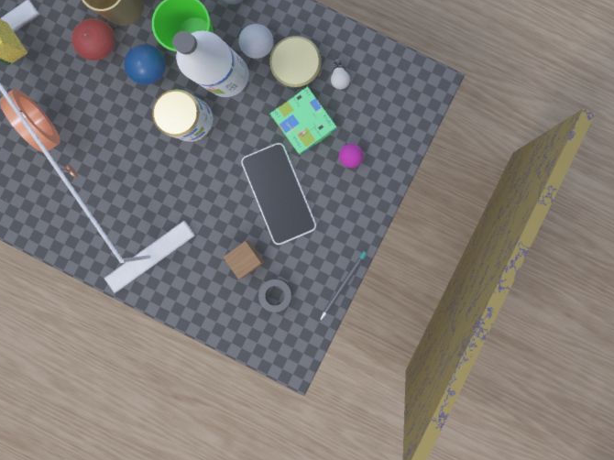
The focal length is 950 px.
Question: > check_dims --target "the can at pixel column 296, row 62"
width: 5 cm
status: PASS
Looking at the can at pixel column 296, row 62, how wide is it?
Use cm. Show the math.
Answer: True size ~ 5.0 cm (your figure)
No estimate is needed, so the answer is 5.0 cm.
